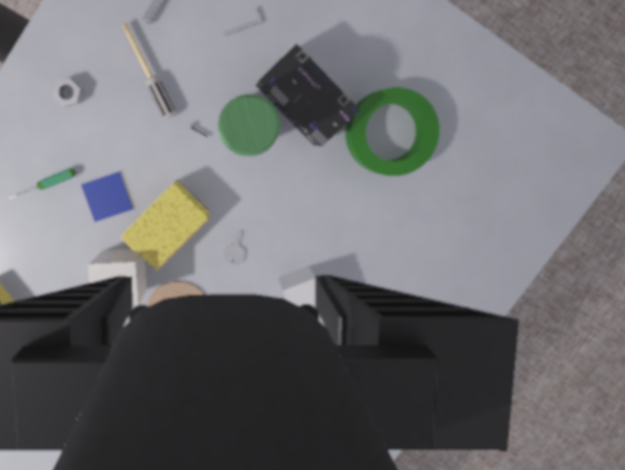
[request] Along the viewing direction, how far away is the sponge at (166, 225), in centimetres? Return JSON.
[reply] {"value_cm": 48}
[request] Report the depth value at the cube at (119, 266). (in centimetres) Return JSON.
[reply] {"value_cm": 46}
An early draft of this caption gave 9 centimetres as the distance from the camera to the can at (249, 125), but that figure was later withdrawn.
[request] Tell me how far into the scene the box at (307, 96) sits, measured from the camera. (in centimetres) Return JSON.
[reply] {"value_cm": 46}
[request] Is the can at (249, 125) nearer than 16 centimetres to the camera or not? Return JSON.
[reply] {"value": false}
